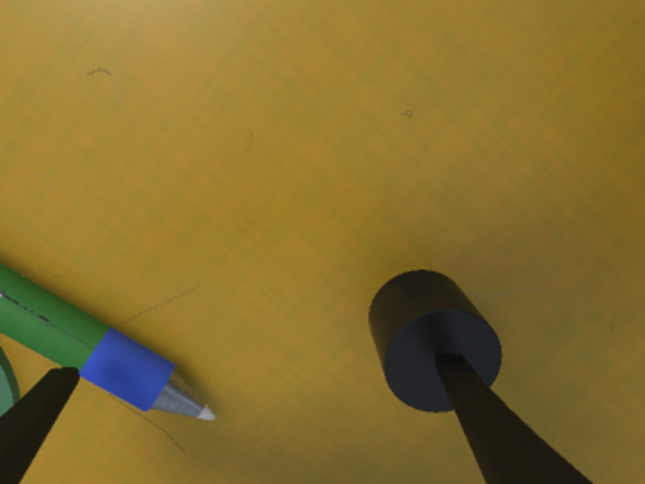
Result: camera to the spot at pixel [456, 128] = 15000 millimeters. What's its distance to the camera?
That 15000 millimeters doesn't fit this picture. I'd estimate 139 millimeters.
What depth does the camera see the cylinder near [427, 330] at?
127 millimeters.
